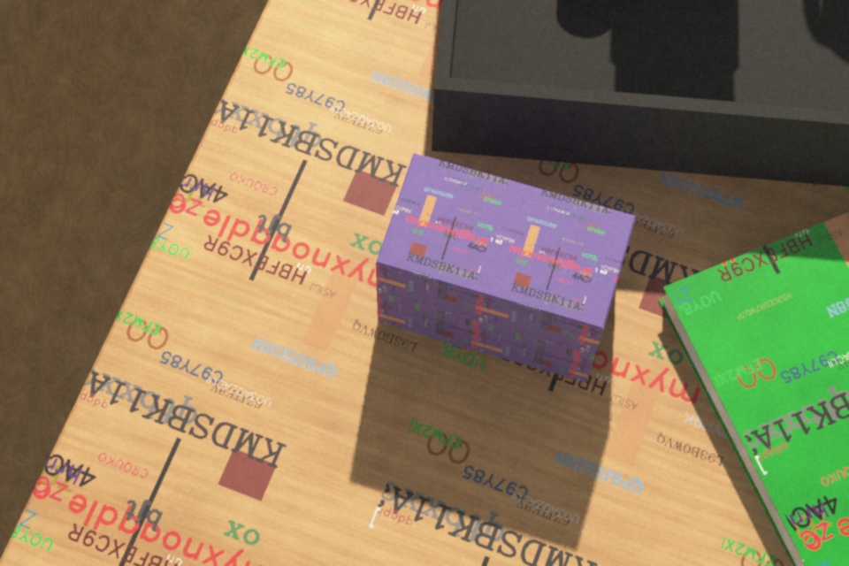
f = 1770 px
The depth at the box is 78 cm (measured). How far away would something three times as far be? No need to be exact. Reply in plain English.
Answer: It works out to 234 cm.
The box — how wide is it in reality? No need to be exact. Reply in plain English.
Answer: The width of the box is 10 cm.
